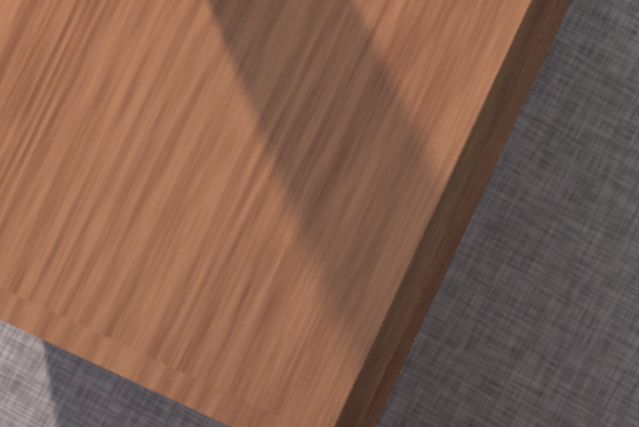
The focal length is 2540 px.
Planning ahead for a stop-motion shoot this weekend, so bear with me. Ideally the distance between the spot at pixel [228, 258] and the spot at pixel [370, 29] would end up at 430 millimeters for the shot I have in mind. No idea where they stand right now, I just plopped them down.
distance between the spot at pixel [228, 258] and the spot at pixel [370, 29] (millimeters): 93
